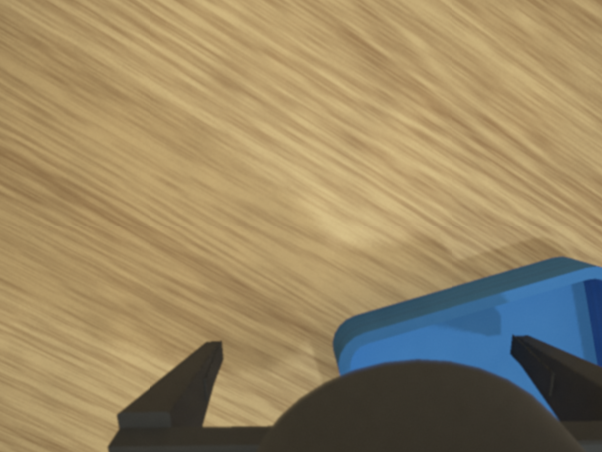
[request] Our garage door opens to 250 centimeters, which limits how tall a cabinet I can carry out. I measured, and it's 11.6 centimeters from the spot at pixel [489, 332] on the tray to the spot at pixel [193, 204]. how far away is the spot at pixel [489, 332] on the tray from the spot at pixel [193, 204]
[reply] 11.6 centimeters
